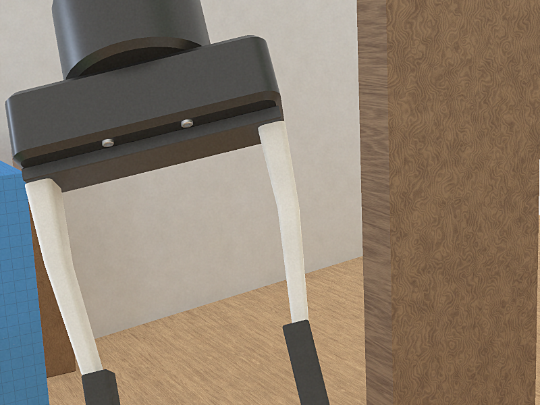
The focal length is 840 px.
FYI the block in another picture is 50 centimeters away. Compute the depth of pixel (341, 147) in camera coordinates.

446.5 centimeters

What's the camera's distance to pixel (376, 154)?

208.9 centimeters

